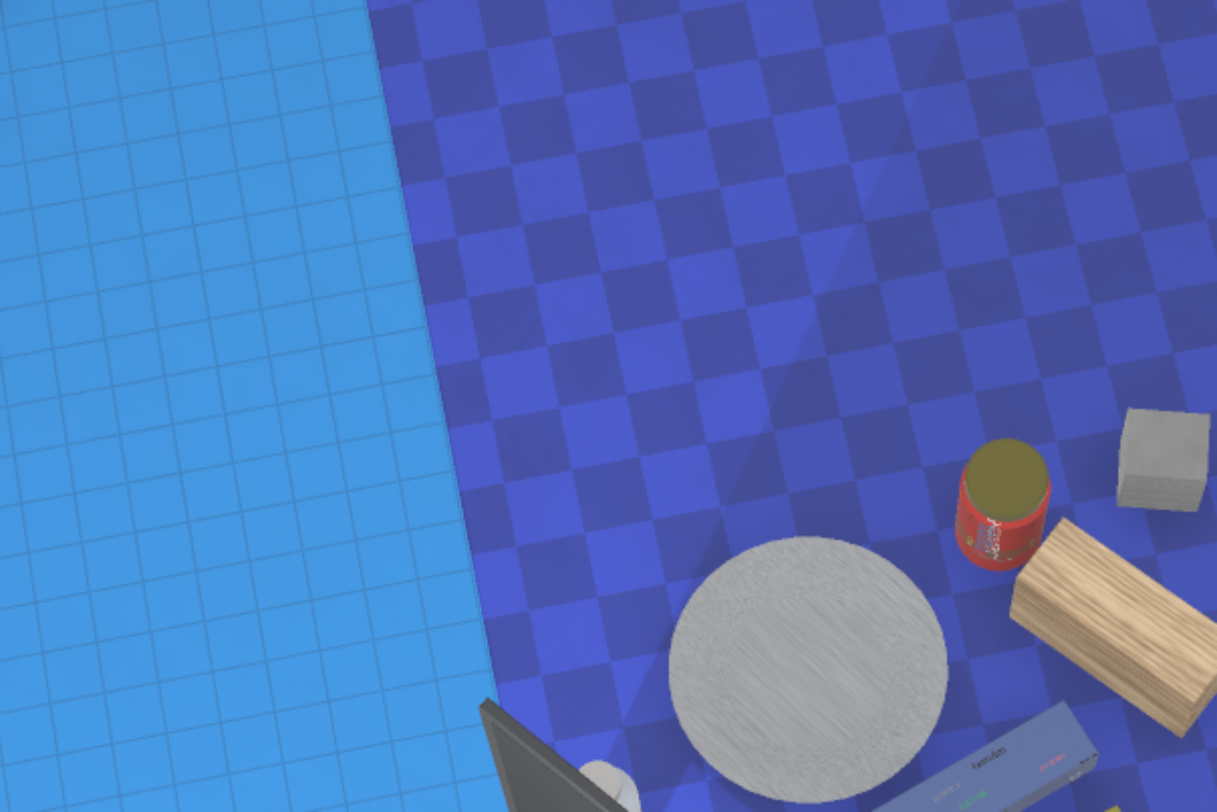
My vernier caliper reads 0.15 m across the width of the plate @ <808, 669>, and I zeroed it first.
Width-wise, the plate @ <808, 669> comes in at 0.15 m.
